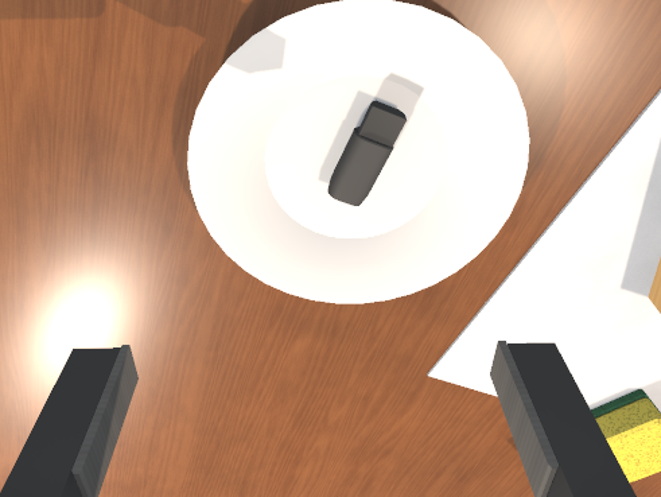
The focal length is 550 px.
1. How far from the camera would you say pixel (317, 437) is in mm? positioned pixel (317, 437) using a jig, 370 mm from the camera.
370
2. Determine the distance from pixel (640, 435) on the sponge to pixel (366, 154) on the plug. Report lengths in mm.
251
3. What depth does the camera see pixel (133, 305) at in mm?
295
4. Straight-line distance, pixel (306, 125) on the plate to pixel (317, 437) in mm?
226
